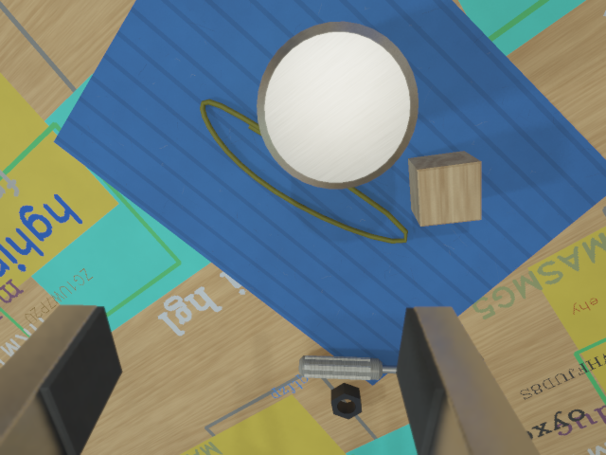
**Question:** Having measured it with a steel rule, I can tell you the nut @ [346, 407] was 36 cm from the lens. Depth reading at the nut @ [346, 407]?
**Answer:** The distance from the camera to the nut @ [346, 407] is 36 cm.

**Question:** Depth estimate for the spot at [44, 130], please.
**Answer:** The distance between the lens and the spot at [44, 130] is 29.8 cm.

